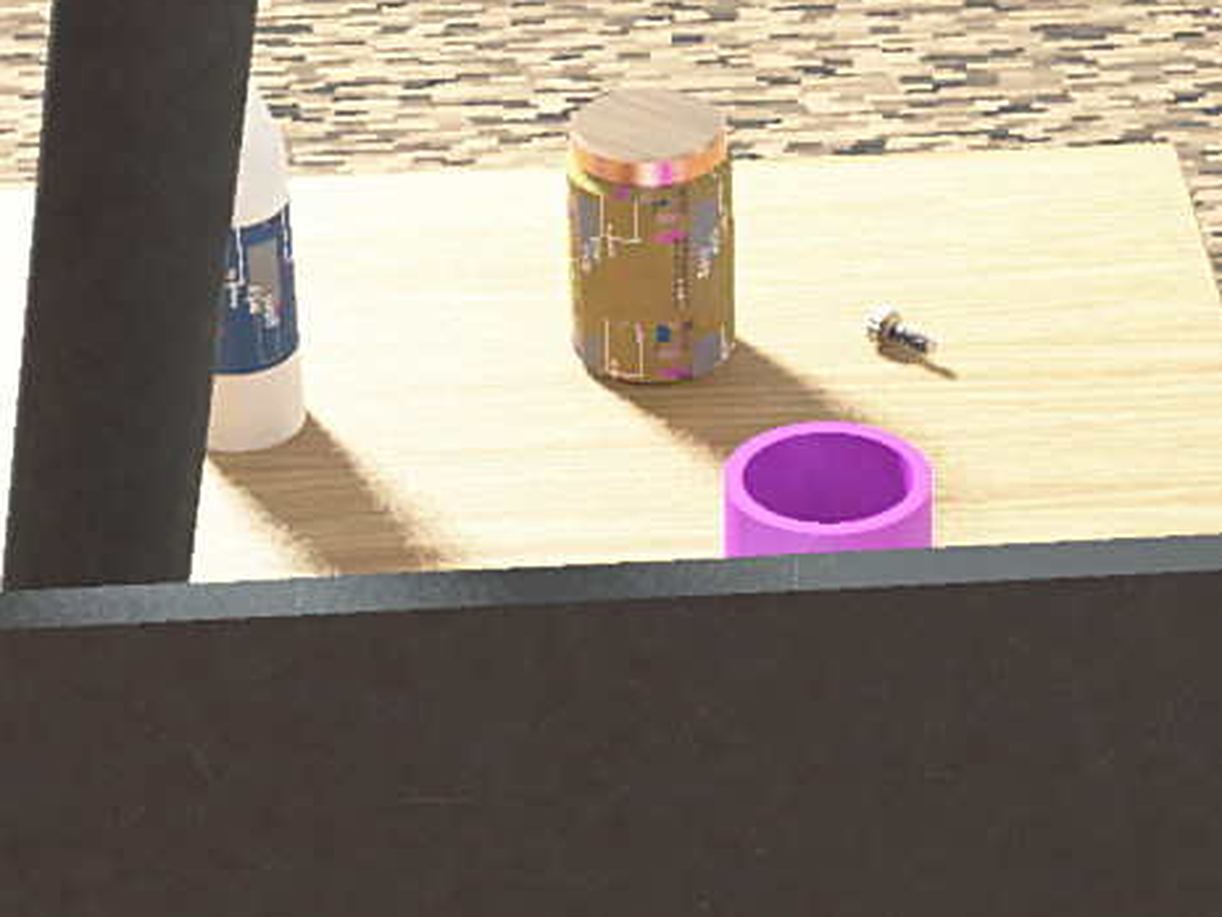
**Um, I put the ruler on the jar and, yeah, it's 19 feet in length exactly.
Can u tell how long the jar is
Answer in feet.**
Roughly 0.4 feet. The 19 feet figure must have the wrong number or unit.

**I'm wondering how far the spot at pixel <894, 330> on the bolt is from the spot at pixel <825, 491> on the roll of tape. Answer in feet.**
roughly 0.5 feet

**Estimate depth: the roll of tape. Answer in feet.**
roughly 7.4 feet

